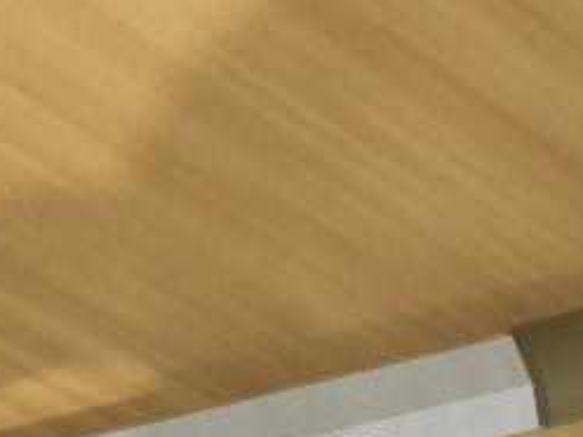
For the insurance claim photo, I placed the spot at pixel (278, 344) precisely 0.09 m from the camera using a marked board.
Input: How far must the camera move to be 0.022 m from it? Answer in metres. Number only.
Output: 0.068
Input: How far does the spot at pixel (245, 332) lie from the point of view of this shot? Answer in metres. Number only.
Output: 0.089
